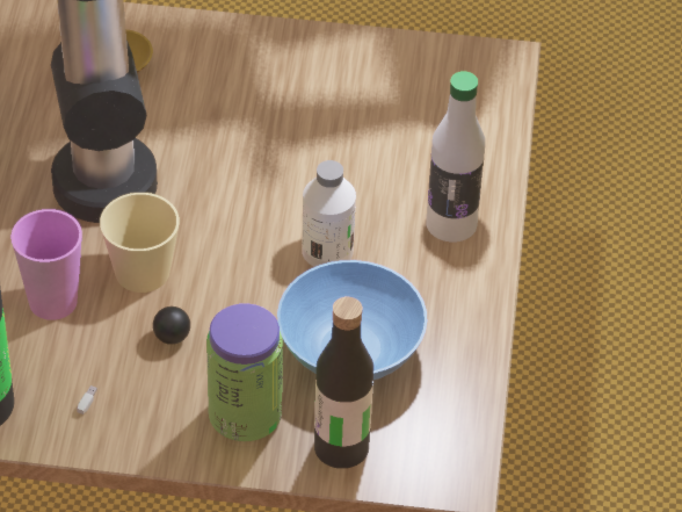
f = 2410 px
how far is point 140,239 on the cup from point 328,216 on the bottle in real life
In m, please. 0.23
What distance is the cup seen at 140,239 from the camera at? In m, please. 2.77
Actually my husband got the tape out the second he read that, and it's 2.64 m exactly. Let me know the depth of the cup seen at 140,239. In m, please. 2.64
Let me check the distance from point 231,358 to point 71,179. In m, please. 0.4
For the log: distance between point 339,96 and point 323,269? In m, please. 0.32
